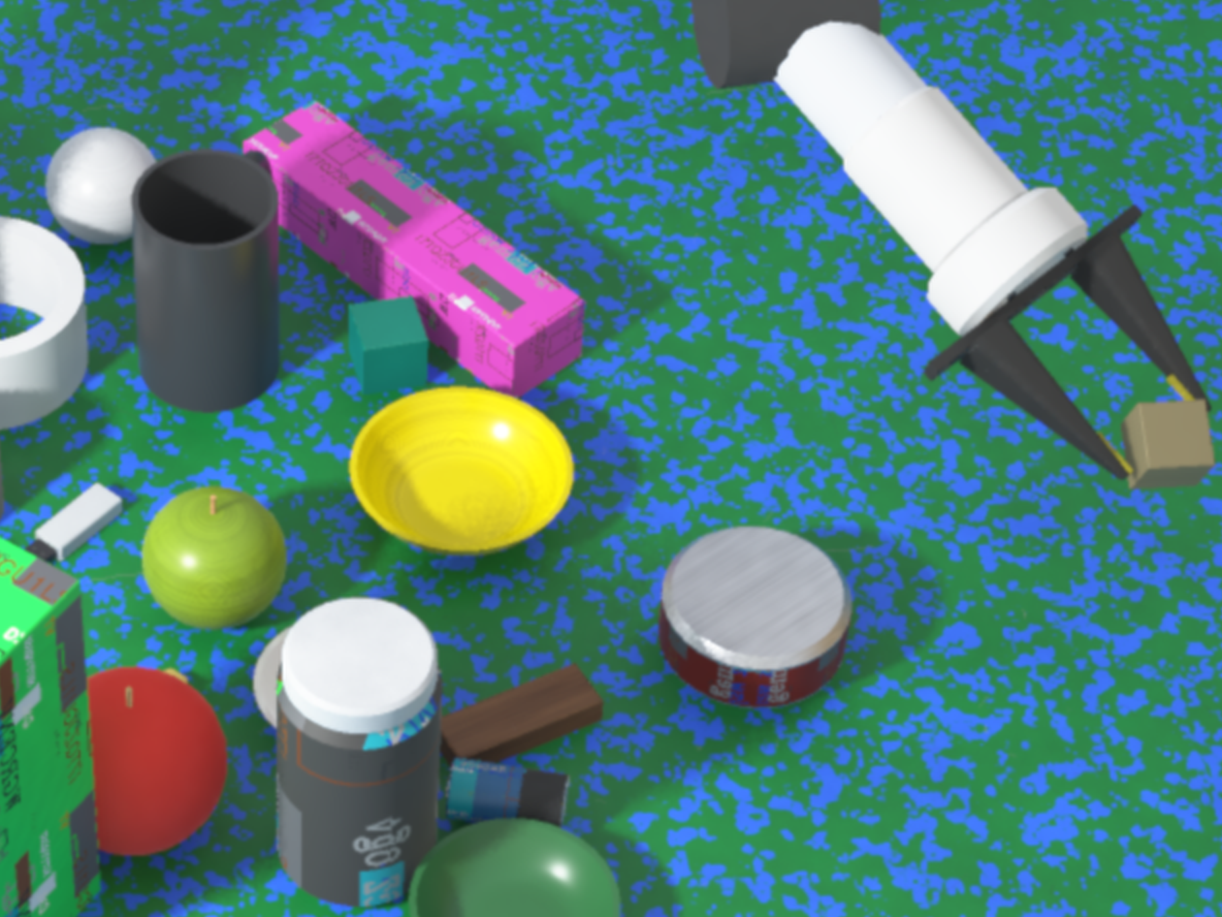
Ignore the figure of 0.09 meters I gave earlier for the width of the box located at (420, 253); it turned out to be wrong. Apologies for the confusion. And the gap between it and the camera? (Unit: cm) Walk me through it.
Physical span ≈ 5.8 cm
Endpoints: (376, 297), (448, 201)
Apparent span = sqrt((448 - 376)^2 + (297 - 201)^2) = 120 px
Focal length ≈ 3850 px
Distance from the camera = focal length * physical span / apparent span = 3850 * 5.8 / 120 = 186.1 cm
